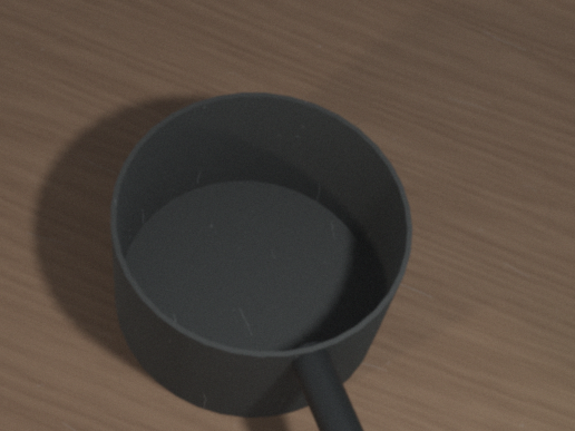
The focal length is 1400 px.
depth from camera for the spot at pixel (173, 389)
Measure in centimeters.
82.6 cm

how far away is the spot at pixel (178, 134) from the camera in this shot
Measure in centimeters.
83.4 cm

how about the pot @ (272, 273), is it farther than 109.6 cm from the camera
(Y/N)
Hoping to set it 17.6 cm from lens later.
N

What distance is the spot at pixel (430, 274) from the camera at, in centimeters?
89.3 cm

